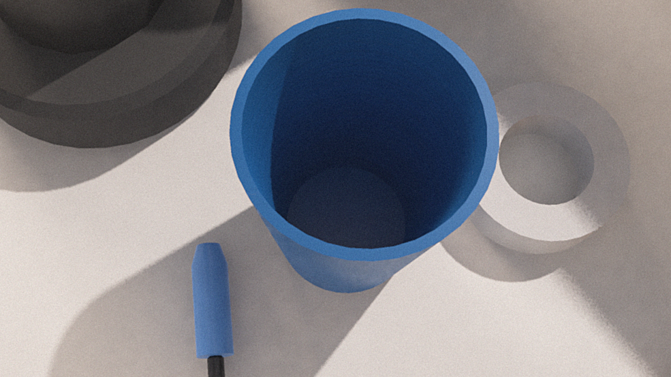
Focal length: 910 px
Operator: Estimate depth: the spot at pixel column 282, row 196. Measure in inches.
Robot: It's 11.7 inches away.
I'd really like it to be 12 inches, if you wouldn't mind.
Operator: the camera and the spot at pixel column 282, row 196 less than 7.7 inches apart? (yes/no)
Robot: no
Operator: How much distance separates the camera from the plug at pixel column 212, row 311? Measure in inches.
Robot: About 11.6 inches from the camera.
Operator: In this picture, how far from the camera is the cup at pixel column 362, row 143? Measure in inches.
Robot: That's 11.8 inches.
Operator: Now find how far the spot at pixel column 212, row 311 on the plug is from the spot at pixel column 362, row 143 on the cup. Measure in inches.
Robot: Roughly 2.9 inches in a straight line.
